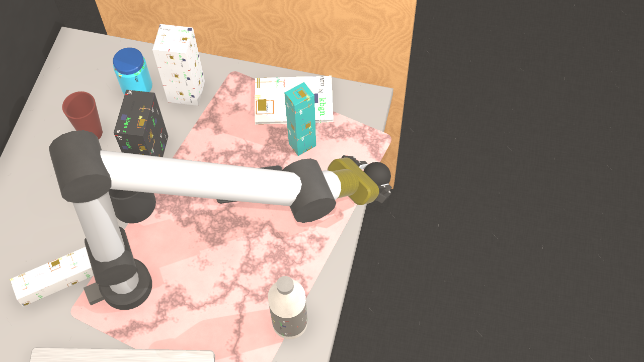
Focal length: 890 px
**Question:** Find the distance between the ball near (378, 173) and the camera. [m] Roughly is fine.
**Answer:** 1.7 m

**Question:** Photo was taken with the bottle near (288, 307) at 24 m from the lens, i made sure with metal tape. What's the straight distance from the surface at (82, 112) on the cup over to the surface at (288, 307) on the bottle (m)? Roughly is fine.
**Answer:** 0.7 m

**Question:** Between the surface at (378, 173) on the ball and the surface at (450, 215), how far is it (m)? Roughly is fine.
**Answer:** 1.1 m

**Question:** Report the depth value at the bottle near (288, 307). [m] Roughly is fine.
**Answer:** About 1.6 m, going by the photo. Is 24 m a typo?

